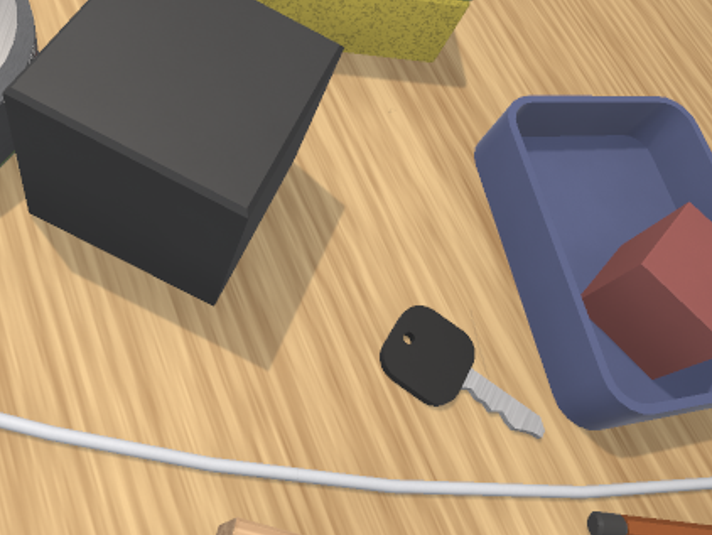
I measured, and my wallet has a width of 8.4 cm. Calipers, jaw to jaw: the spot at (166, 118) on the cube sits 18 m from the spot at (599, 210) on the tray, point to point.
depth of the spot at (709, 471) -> 23.4 cm
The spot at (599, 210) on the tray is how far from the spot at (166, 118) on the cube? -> That 18 m doesn't fit this picture. I'd estimate 17.7 cm.
